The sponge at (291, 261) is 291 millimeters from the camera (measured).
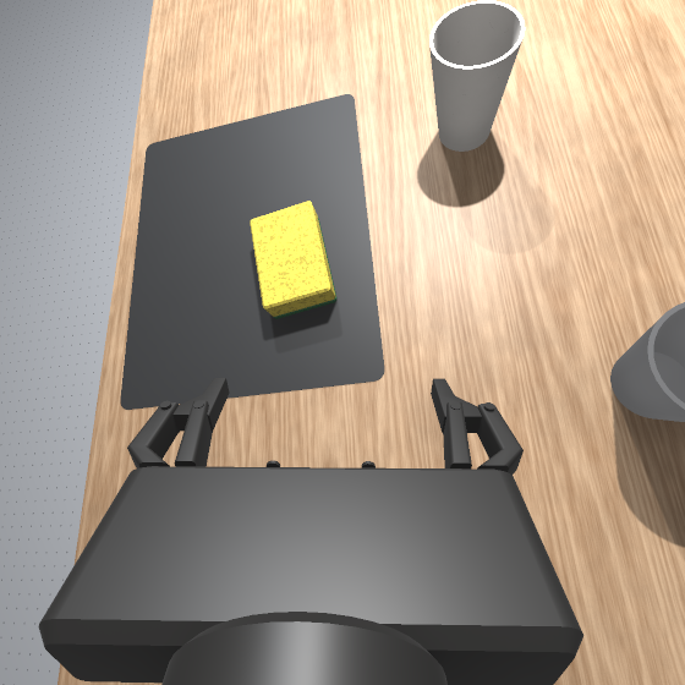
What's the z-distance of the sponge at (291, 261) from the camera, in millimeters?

291

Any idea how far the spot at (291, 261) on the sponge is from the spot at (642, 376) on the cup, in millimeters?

232

